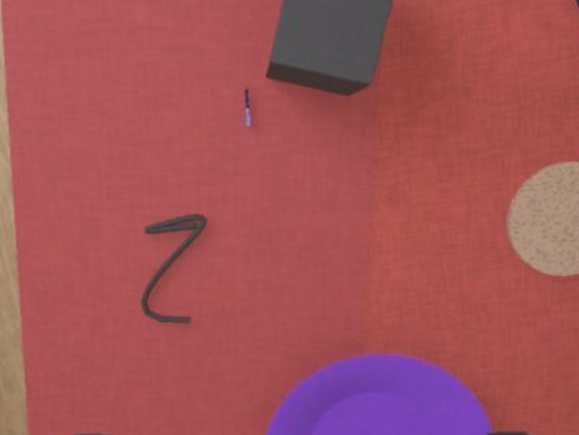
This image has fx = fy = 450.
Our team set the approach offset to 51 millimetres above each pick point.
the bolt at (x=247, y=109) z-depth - 338 millimetres
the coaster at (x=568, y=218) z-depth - 377 millimetres
